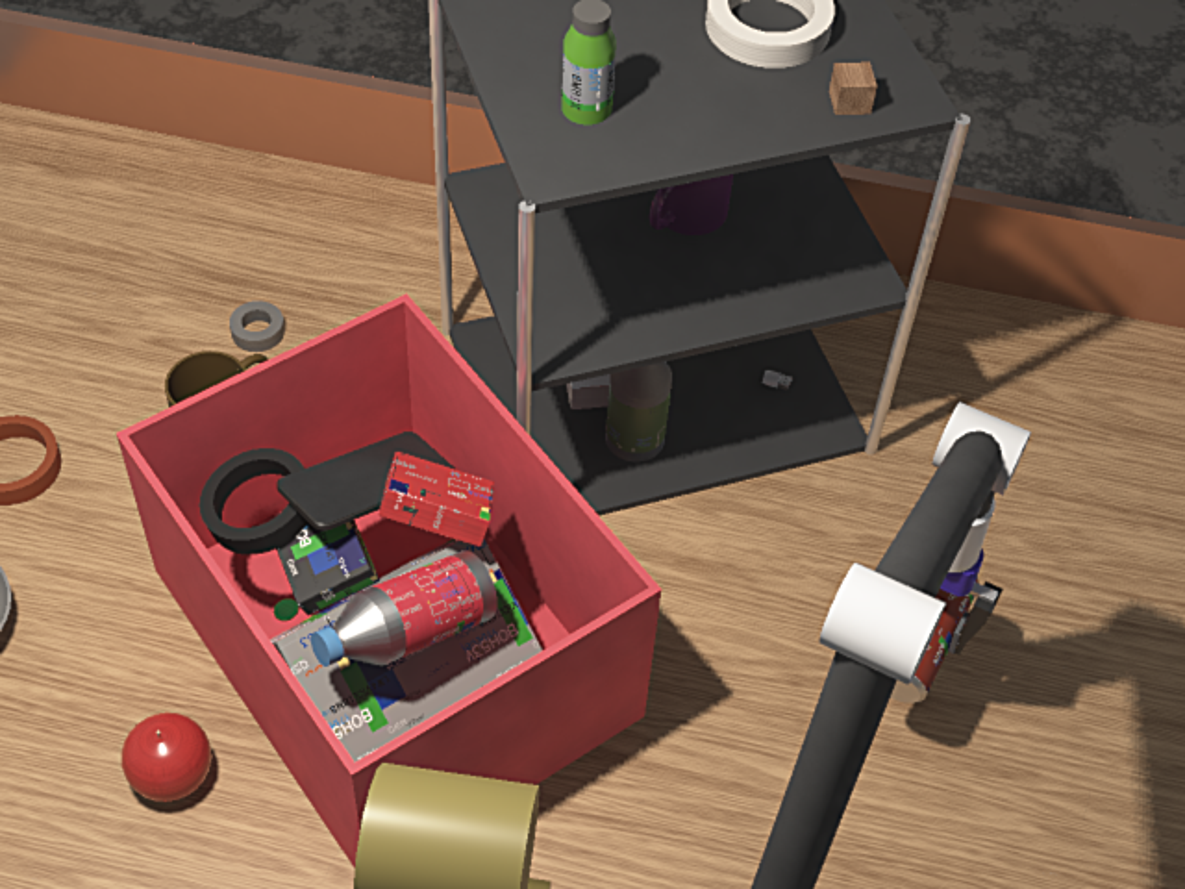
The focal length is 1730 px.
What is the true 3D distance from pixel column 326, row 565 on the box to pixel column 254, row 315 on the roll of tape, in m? 0.45
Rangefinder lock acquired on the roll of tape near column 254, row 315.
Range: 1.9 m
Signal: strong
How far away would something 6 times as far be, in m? 11.4
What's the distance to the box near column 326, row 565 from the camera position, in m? 1.55
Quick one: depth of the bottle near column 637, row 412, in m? 1.73
